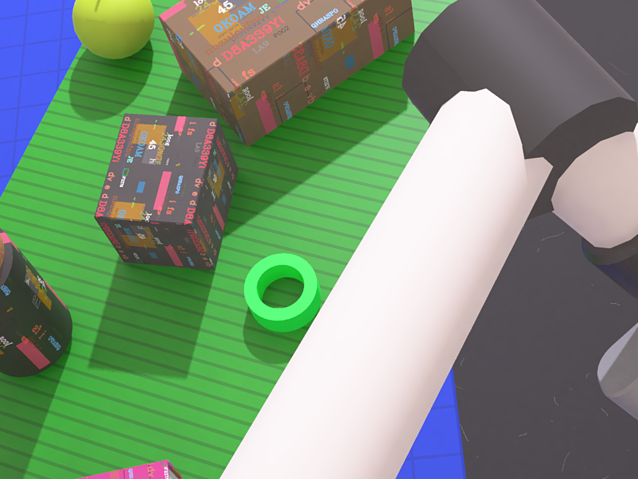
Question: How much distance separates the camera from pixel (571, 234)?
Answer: roughly 169.1 centimeters

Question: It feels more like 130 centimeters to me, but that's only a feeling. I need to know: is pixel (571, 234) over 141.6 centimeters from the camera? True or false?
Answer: true

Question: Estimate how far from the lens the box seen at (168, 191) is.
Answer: roughly 72.2 centimeters

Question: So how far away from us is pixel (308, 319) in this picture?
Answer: roughly 73.4 centimeters

